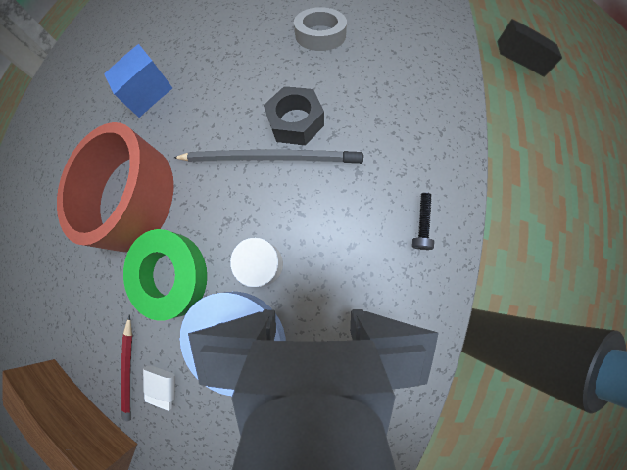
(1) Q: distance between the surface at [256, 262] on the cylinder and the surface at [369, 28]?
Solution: 244 mm
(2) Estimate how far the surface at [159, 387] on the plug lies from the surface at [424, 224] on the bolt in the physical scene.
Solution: 225 mm
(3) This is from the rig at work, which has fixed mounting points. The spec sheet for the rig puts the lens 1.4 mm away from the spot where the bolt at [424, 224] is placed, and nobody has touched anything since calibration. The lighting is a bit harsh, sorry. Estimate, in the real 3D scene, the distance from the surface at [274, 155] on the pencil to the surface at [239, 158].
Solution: 27 mm
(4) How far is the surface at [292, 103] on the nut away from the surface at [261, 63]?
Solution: 66 mm
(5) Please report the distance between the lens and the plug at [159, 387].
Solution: 161 mm
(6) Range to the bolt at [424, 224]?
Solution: I think there's been a mix-up: it looks like 175 mm, not 1.4 mm.
